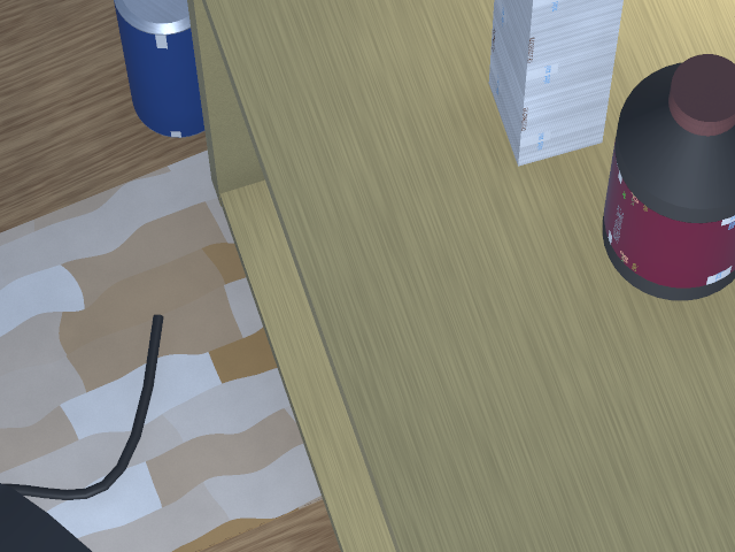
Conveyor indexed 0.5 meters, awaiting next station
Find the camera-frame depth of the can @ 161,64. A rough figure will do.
approx. 1.6 meters
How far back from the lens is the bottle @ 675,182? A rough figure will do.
approx. 1.2 meters
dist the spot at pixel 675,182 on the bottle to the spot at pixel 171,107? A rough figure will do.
approx. 0.5 meters
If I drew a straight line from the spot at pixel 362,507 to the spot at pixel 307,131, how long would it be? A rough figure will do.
approx. 0.3 meters
